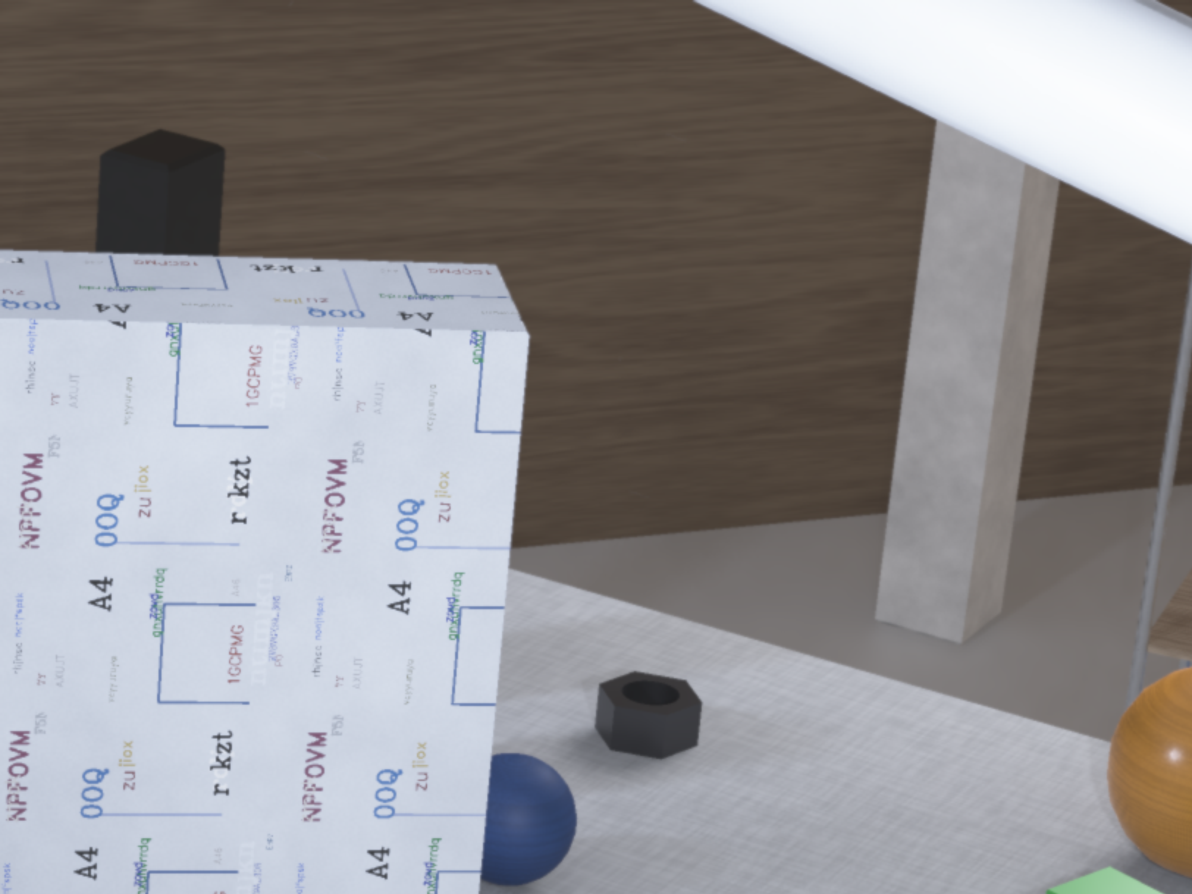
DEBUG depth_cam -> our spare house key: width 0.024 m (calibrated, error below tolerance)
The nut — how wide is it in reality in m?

0.04 m

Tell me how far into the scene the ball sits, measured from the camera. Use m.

1.45 m

